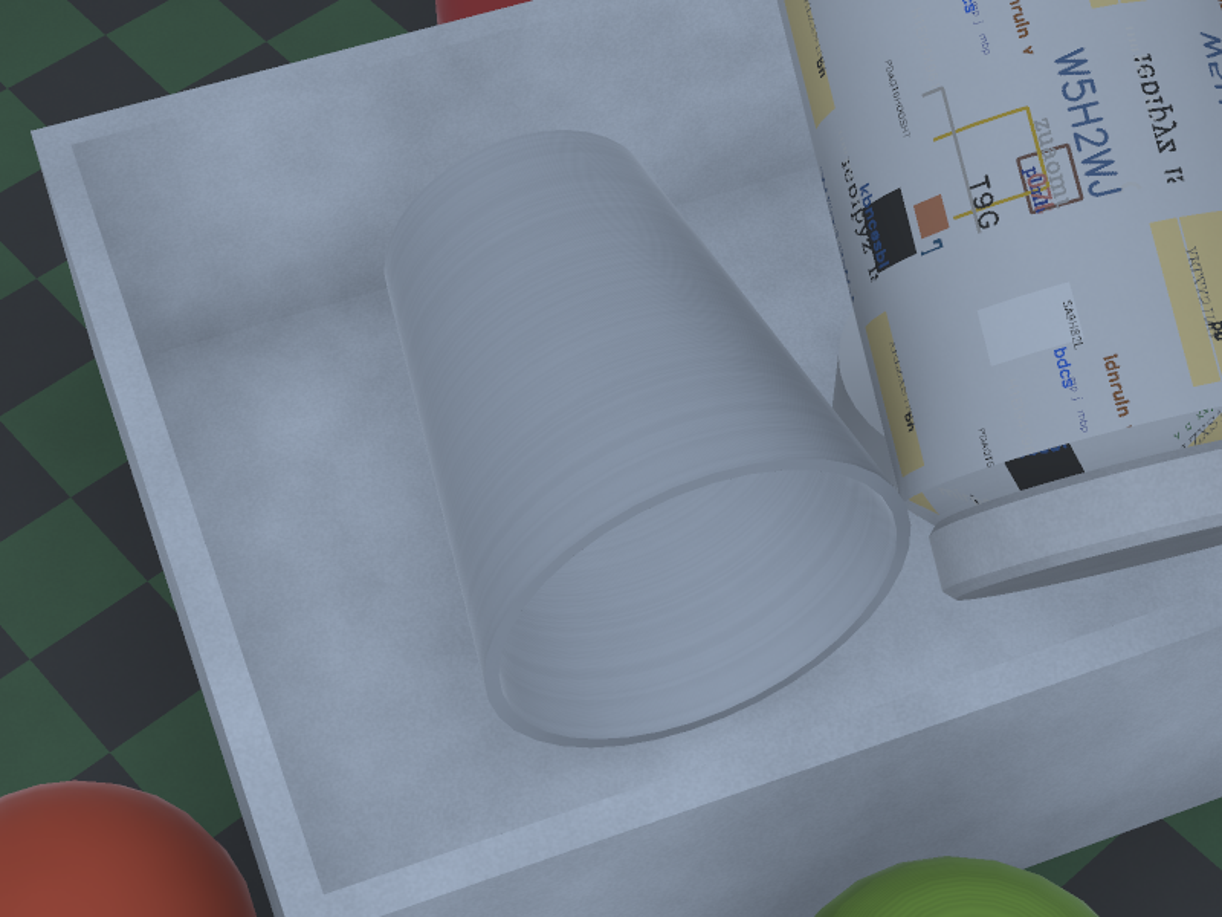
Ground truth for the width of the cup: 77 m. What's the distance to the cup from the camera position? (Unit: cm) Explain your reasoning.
77 m can't be right, so I'll go by the picture.
Physical size ≈ 7.7 cm
Edges: (434, 475), (810, 381)
Size in the image = √((810 - 434)² + (475 - 381)²) = 388 px
Focal length ≈ 2300 px
Distance = focal length × physical size / size in the image = 2300 × 7.7 / 388 = 45.6 cm
